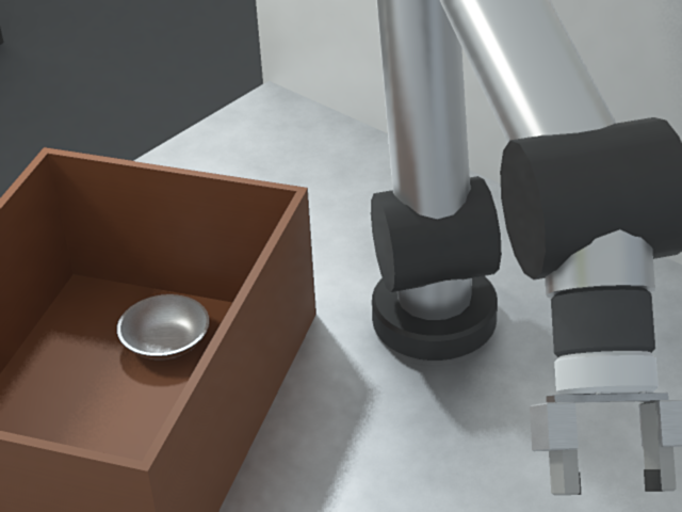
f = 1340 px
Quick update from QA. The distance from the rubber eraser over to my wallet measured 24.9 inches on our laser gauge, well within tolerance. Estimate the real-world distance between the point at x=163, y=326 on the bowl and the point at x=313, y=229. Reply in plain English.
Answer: A straight line from the point at x=163, y=326 on the bowl to the point at x=313, y=229 would be 9.3 inches long.
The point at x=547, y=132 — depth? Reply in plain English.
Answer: The range from the camera to the point at x=547, y=132 is 38.4 inches.
